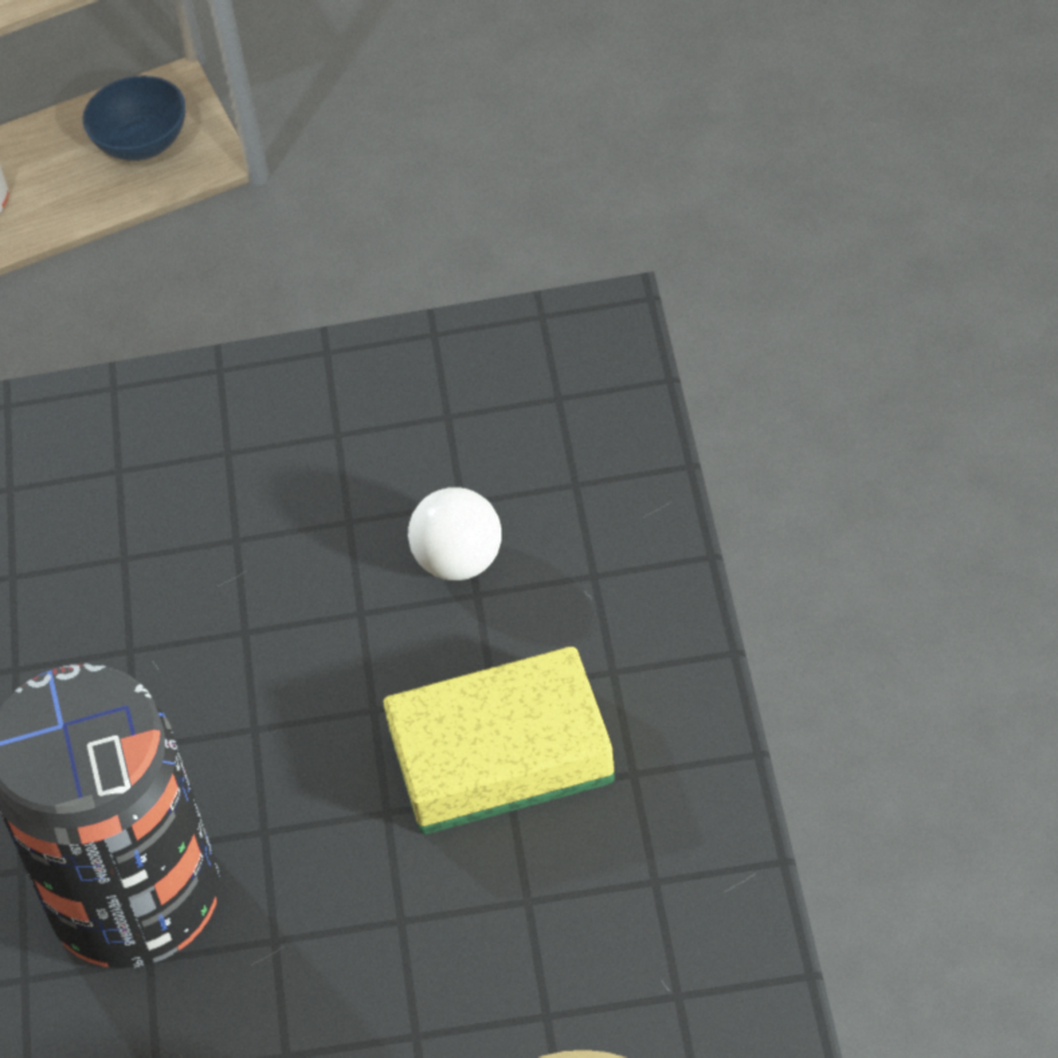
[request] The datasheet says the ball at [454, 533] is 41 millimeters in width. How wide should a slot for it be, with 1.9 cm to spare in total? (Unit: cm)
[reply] 6 cm
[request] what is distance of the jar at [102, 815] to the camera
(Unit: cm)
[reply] 103.1 cm
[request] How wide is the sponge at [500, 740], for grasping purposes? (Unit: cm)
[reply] 6.1 cm
